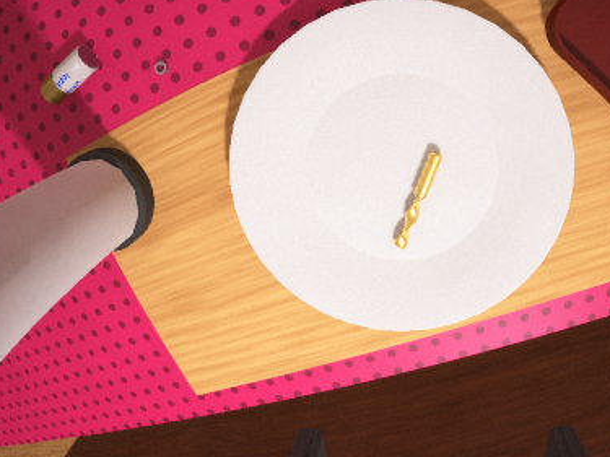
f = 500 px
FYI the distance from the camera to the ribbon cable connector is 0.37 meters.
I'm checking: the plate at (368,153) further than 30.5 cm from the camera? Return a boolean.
true
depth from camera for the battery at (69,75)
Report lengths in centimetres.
about 36.2 cm
